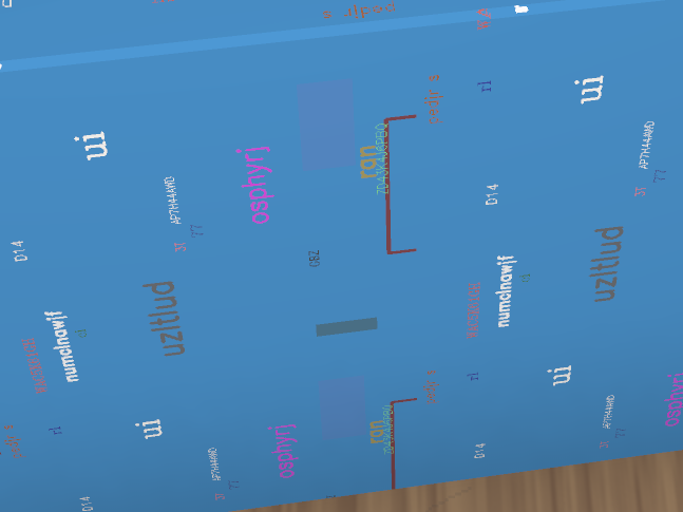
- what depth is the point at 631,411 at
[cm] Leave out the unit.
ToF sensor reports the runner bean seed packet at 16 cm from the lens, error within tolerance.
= 24.8
